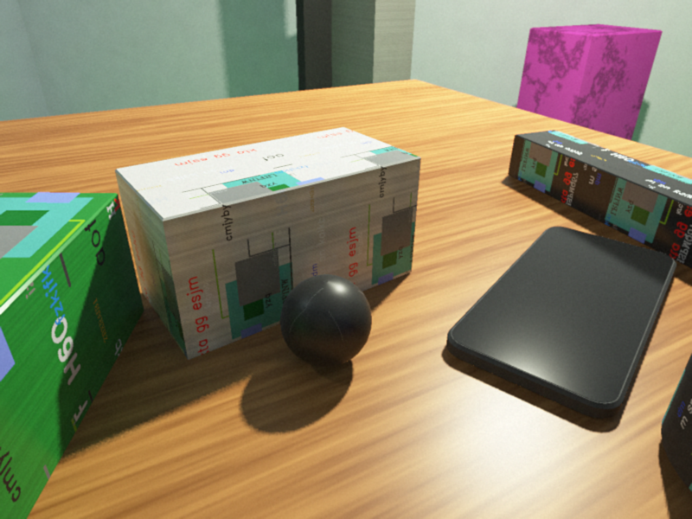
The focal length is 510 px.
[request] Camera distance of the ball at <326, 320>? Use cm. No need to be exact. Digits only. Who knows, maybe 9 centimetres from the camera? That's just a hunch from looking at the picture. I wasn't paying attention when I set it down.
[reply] 20
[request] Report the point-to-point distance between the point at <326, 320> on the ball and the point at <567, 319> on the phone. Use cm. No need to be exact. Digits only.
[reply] 12
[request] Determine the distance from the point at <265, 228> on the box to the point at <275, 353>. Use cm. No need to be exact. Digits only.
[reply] 6
